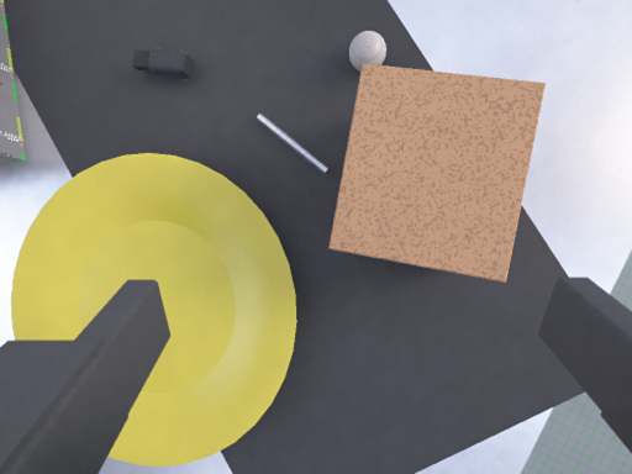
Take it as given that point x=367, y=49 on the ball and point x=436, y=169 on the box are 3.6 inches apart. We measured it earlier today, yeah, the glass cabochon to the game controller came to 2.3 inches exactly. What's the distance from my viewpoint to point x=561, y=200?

7.5 inches

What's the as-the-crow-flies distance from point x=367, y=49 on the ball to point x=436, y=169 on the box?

3.6 inches

